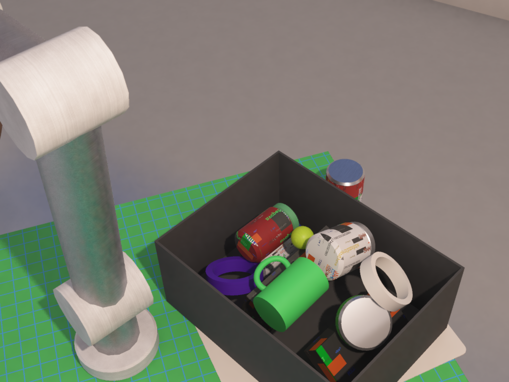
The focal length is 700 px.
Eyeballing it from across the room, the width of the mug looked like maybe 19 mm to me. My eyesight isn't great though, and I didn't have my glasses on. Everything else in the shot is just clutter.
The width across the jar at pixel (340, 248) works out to 76 mm.
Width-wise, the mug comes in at 118 mm.
